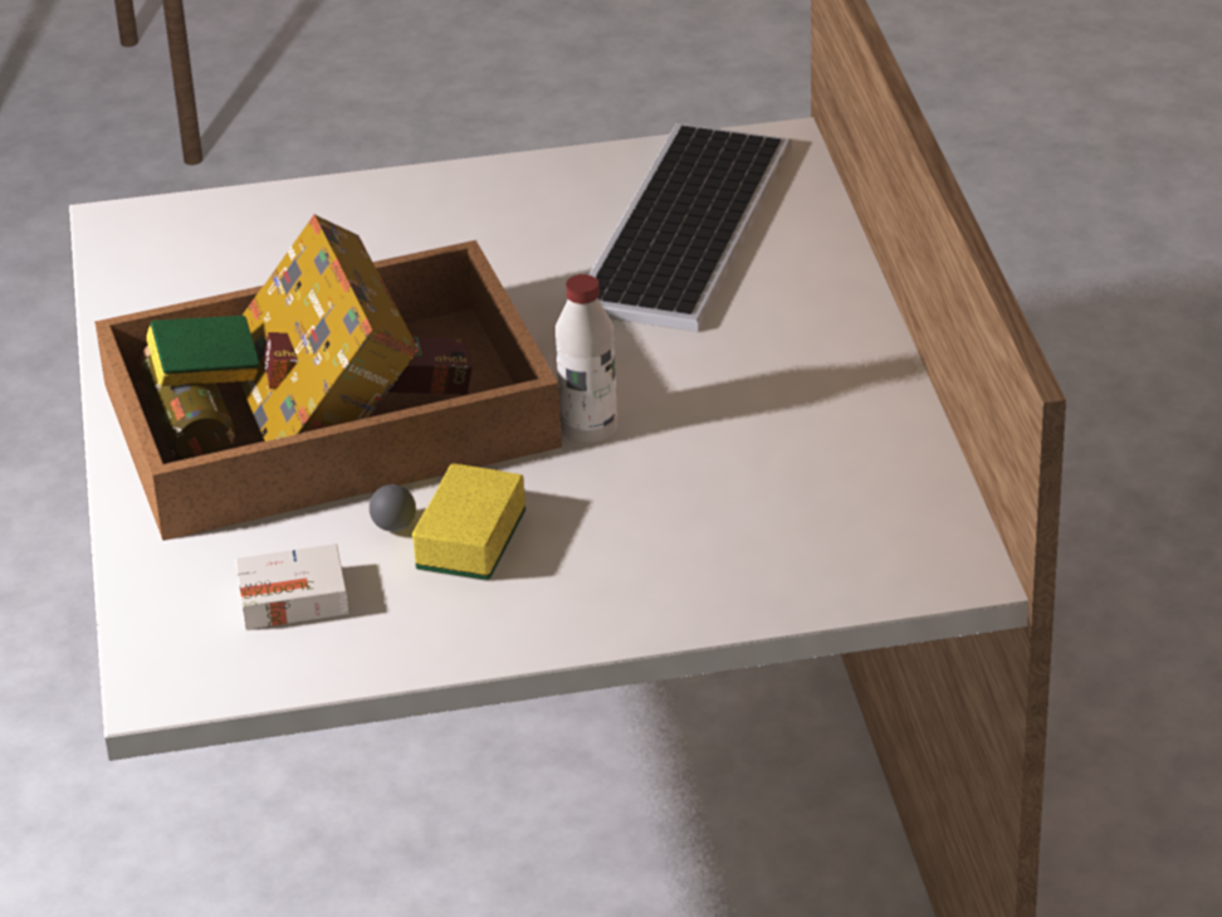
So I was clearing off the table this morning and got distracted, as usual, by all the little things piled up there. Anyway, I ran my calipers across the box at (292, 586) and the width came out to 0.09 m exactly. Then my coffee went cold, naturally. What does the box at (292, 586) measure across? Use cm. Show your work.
Real size ≈ 9.0 cm (given)
So the width is 9.0 cm.
